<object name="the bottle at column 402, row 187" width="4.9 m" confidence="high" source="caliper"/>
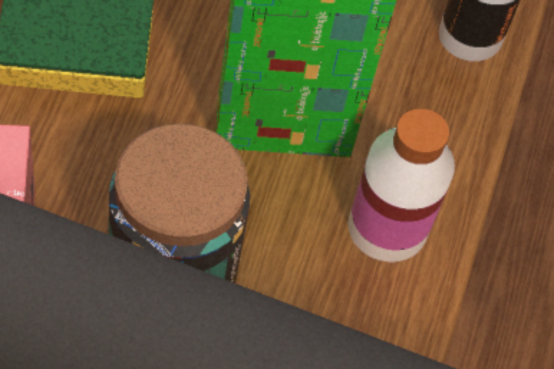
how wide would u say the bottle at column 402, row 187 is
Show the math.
4.9 m can't be right, so I'll go by the picture.
Distance: about 83.7 cm
Endpoints: (364, 171), (443, 198)
Apparent span = sqrt((443 - 364)^2 + (198 - 171)^2) = 83 px
Focal length: about 1400 px
Actual span = distance * apparent span / focal length = 83.7 * 83 / 1400 = 5.0 cm
